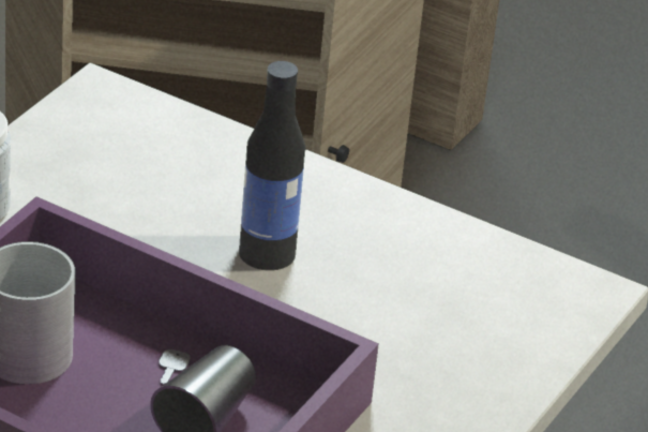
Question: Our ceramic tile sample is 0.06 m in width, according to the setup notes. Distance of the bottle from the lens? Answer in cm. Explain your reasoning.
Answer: Physical span ≈ 5.8 cm
Edge pixels: (246, 163), (303, 168)
Span in the image = √((303 - 246)² + (168 - 163)²) = 57 px
Focal length ≈ 2380 px
Distance from the camera = focal length × physical span / span in the image = 2380 × 5.8 / 57 = 242.2 cm
